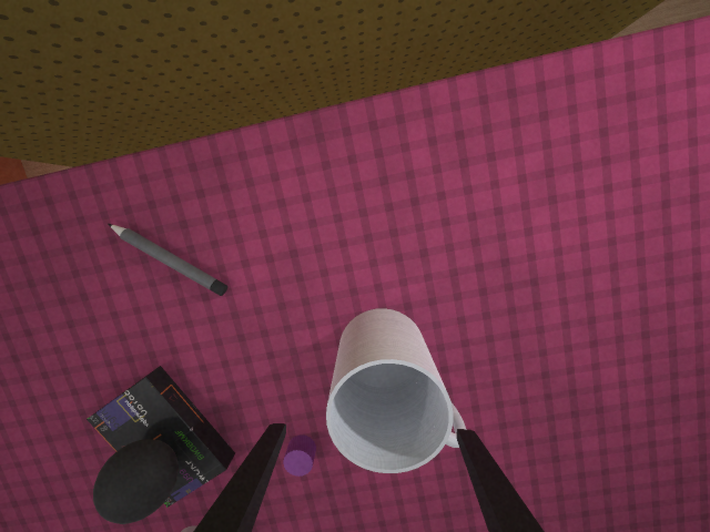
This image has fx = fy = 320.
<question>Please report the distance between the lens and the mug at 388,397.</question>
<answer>approx. 0.32 meters</answer>
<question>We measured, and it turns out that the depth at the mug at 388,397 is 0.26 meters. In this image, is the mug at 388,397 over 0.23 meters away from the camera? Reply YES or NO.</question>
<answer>YES</answer>
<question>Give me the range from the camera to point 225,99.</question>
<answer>approx. 0.68 meters</answer>
